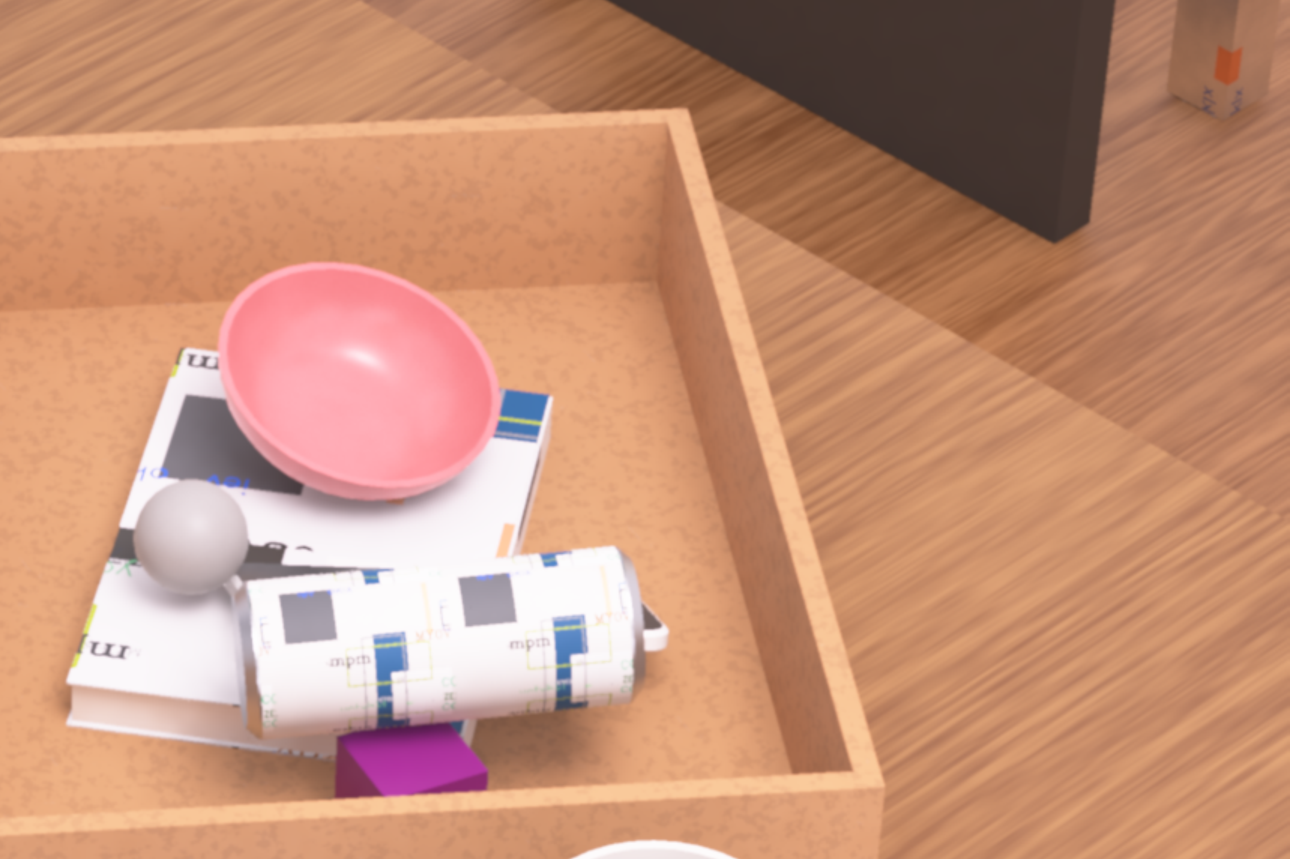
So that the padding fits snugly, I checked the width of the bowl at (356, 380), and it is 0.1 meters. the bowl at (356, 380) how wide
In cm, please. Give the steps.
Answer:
Physical size = 10.0 cm (from the question)
There's nothing to calculate: the width is 10.0 cm.
